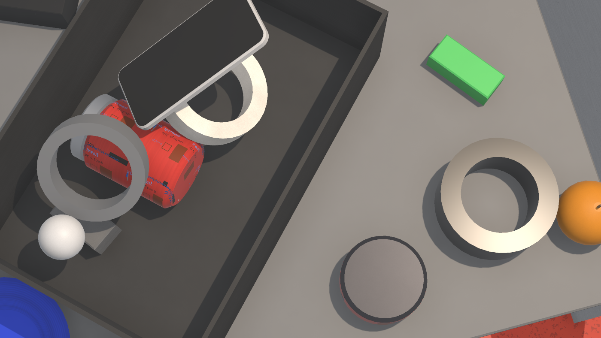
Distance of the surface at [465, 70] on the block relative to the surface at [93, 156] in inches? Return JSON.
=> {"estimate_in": 15.2}
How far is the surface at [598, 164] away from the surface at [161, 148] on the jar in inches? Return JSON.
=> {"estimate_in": 25.6}
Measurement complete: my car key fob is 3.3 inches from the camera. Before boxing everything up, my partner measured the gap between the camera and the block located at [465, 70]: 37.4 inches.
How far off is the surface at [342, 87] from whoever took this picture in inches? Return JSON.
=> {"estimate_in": 33.4}
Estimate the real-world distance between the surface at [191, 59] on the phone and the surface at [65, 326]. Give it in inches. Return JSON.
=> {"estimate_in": 11.5}
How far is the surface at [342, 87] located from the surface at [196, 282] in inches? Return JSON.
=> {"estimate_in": 9.8}
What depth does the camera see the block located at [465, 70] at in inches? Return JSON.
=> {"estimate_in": 37.4}
